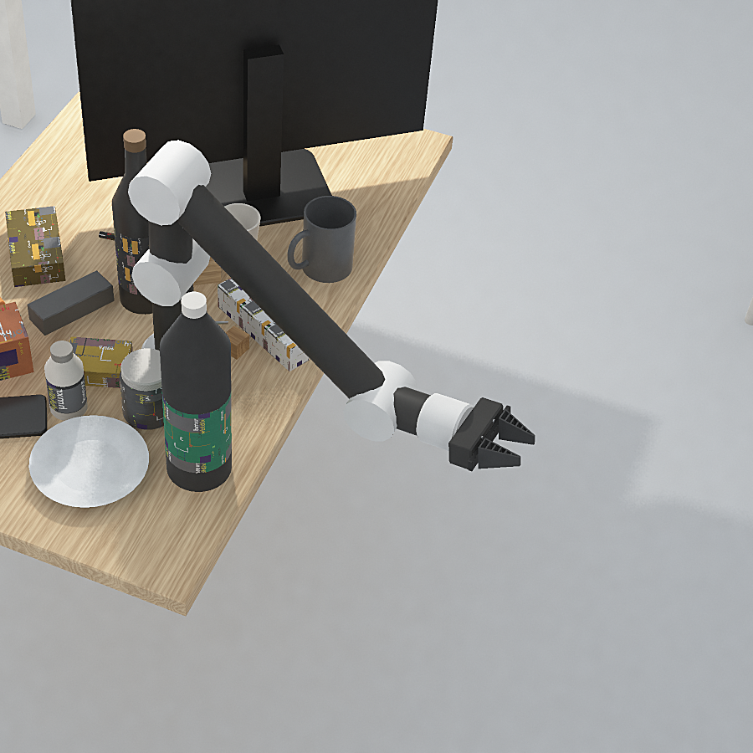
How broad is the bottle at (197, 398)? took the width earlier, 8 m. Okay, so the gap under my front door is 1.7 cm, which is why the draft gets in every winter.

Roughly 8 cm. The 8 m figure must have the wrong number or unit.

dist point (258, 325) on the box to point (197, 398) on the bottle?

About 32 cm.

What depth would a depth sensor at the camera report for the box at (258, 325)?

About 209 cm.

